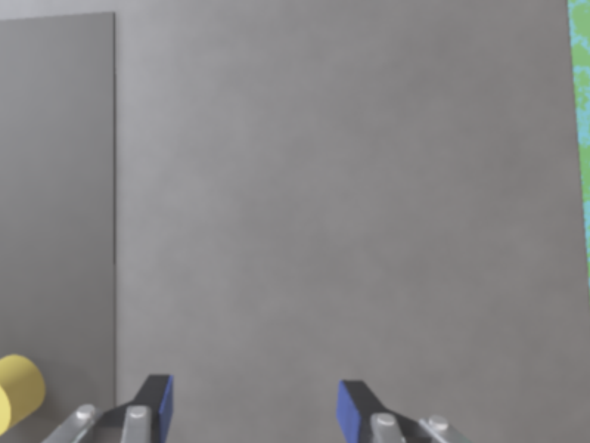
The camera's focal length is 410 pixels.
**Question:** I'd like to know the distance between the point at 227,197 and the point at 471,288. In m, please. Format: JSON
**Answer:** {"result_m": 0.175}

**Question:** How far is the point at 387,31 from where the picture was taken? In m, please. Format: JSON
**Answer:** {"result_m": 0.282}

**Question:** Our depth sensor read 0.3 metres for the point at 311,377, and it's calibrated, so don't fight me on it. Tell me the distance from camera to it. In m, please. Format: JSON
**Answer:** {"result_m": 0.3}

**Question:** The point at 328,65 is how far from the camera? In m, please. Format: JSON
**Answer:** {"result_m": 0.287}

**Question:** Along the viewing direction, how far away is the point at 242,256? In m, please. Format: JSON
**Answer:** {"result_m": 0.299}

